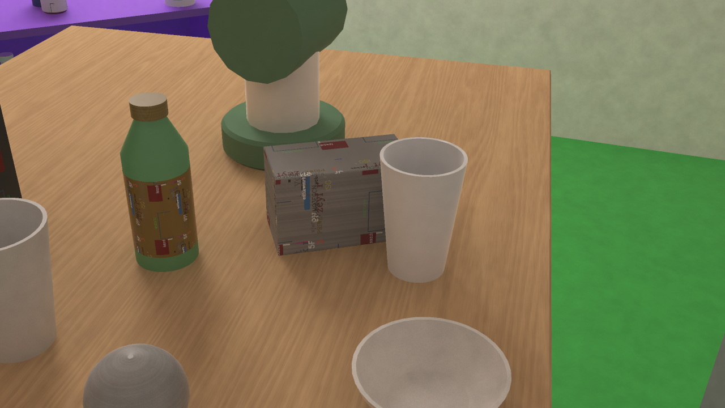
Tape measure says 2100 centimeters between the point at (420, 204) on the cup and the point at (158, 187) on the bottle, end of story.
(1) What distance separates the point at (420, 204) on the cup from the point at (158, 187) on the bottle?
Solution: I think there's been a mix-up: it looks like 21.6 centimeters, not 2100 centimeters.
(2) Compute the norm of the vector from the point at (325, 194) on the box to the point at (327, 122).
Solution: 20.9 centimeters or so.
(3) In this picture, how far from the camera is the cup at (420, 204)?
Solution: Its depth is about 61.8 centimeters.
